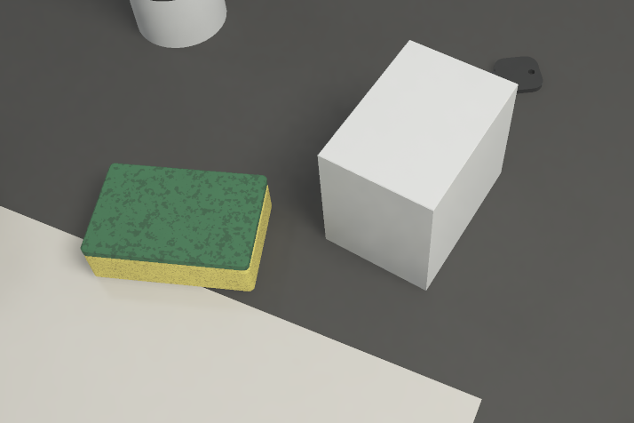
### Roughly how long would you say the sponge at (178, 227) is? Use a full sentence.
The overall length of the sponge at (178, 227) works out to 0.09m.

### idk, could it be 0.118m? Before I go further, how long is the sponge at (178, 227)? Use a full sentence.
The span of the sponge at (178, 227) along its longest direction is 0.09m.

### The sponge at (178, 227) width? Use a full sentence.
For the sponge at (178, 227), the width is 0.061m.

